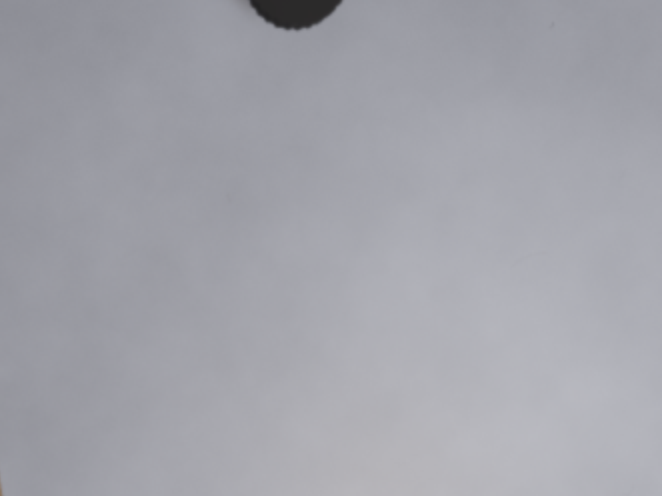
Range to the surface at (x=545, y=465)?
0.4 metres
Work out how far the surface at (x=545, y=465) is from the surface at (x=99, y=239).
0.194 metres
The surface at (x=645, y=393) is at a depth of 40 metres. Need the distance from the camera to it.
It looks closer to 0.403 metres, so I'd double-check that 40 metres.
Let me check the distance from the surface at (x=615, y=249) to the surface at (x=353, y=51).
0.126 metres
